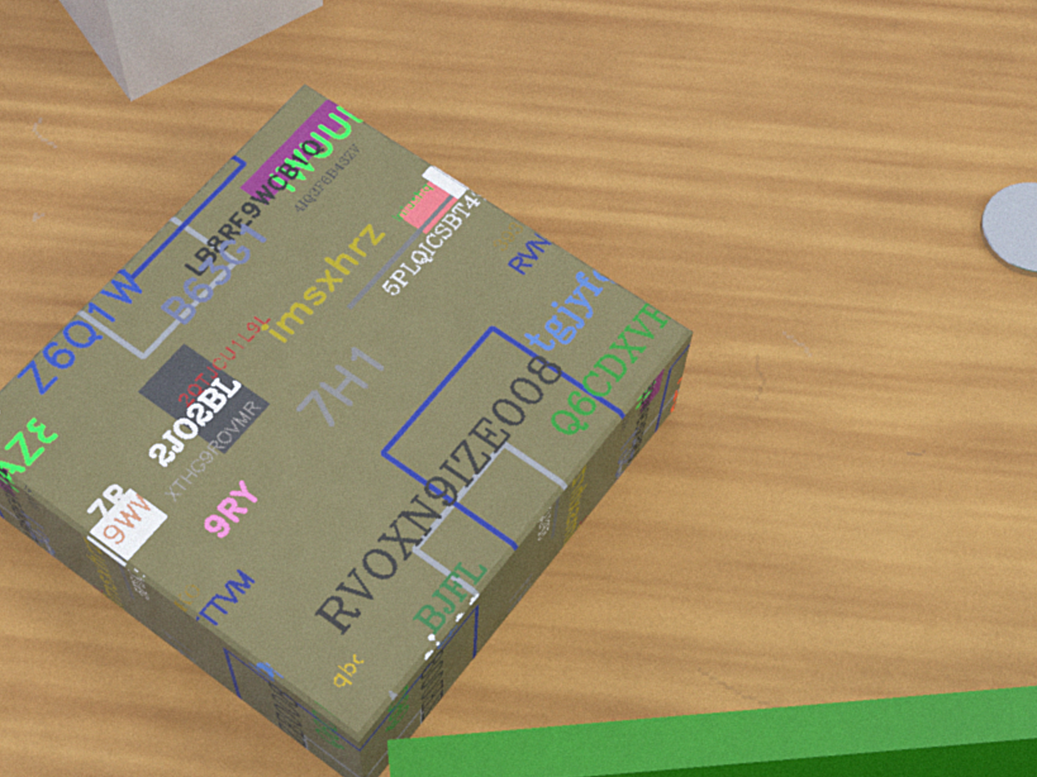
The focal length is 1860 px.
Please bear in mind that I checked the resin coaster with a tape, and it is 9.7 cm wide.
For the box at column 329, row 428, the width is 8.1 cm.
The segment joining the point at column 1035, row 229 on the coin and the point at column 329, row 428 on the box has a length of 13.5 cm.
